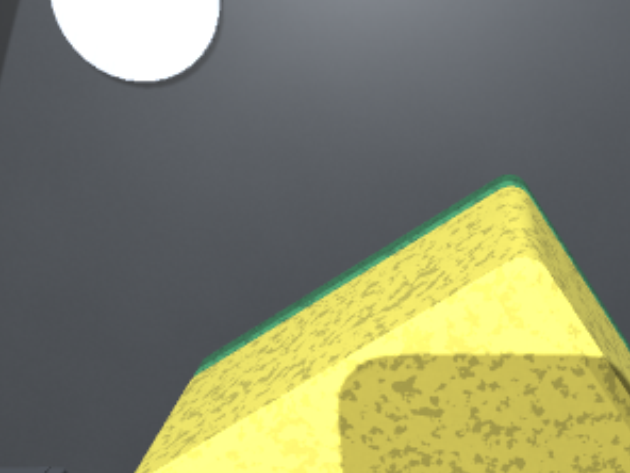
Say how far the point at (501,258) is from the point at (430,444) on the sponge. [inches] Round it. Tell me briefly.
Somewhere around 1 inch.

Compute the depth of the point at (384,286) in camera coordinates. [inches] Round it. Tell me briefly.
Roughly 5 inches from the viewpoint.

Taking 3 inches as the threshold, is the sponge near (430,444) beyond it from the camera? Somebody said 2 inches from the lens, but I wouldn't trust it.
Yes

